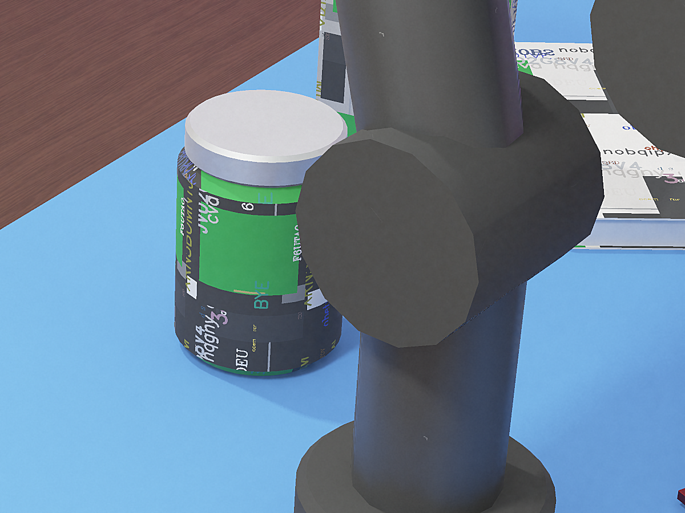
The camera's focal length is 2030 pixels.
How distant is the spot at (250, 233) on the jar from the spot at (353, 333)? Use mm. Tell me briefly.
About 101 mm, straight-line.

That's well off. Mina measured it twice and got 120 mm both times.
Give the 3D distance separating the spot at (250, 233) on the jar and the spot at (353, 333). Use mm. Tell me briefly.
No need to estimate: it's 120 mm.

